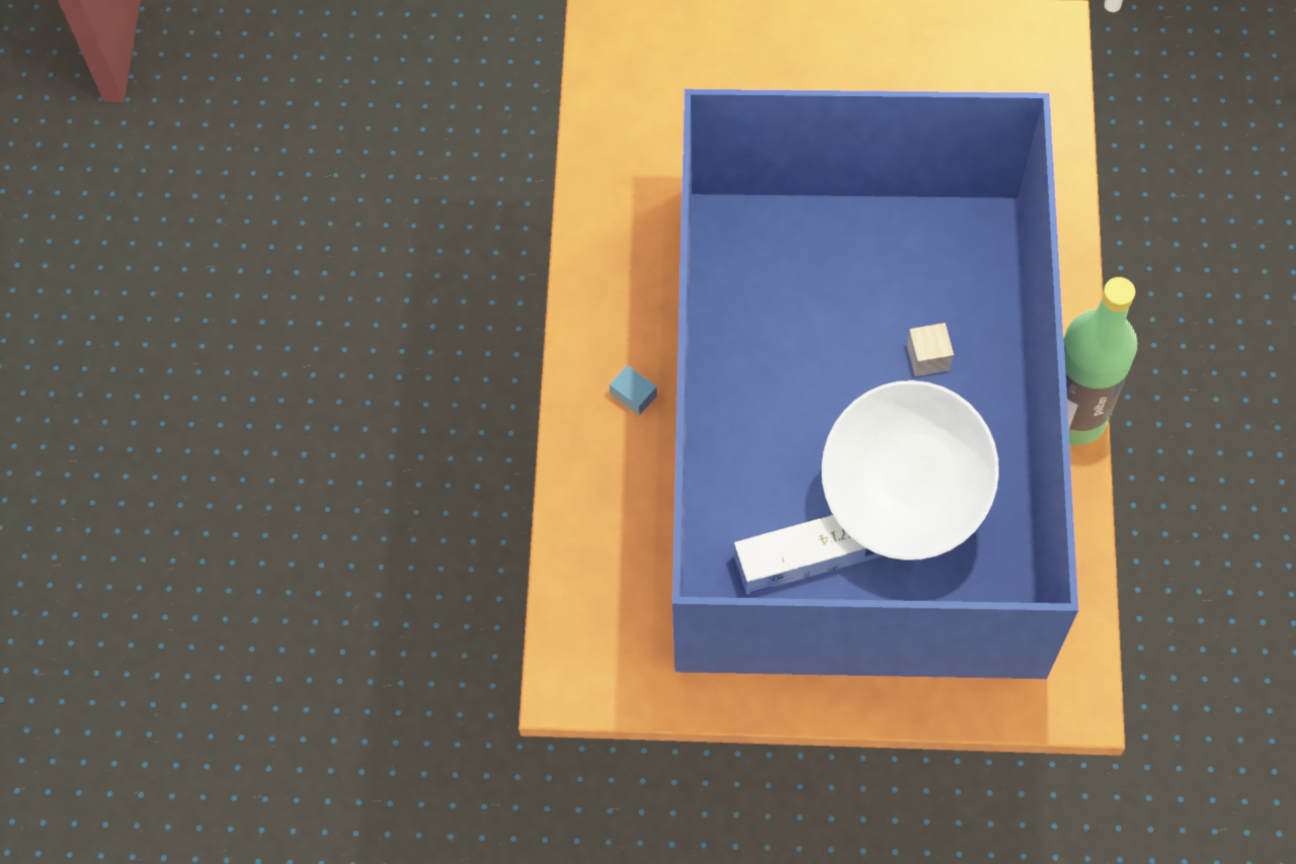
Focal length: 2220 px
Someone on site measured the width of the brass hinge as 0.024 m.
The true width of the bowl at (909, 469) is 0.19 m.
